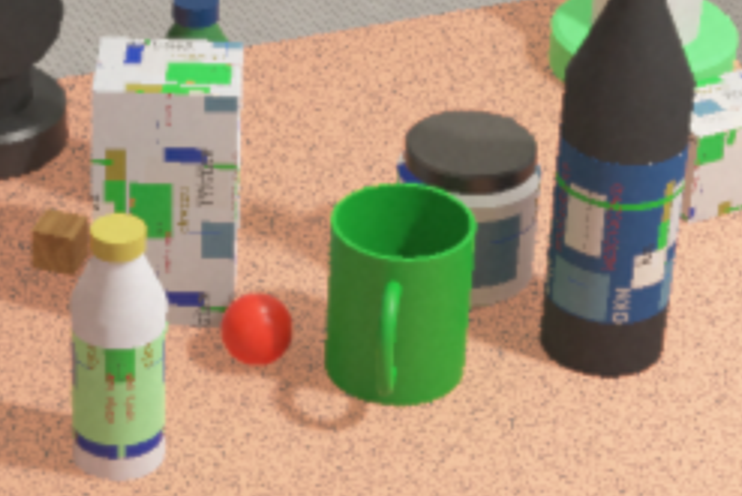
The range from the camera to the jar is 1.73 meters.
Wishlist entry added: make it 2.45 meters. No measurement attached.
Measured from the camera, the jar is 1.73 meters away.
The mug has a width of 0.08 meters.
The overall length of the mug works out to 0.13 meters.
